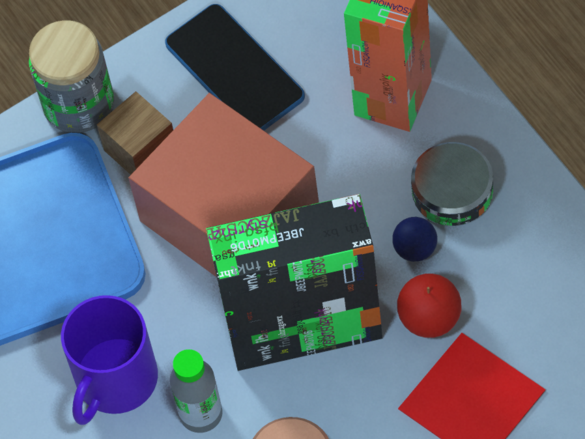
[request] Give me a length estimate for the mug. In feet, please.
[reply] 0.4 ft
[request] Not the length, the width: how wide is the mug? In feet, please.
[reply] 0.3 ft
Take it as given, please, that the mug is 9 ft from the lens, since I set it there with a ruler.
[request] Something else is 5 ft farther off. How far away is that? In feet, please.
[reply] 14 ft
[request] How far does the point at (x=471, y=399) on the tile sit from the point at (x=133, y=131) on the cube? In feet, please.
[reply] 1.5 ft
